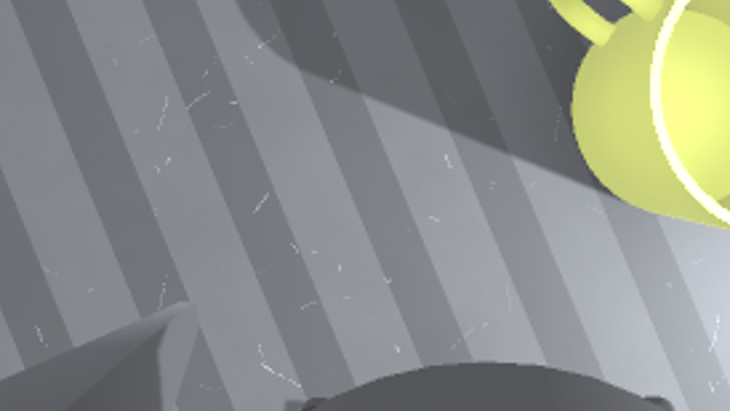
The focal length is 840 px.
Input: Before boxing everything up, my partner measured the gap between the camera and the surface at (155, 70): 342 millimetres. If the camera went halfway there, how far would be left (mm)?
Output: 171 millimetres
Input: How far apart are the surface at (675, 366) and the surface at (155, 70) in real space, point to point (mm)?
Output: 242 millimetres
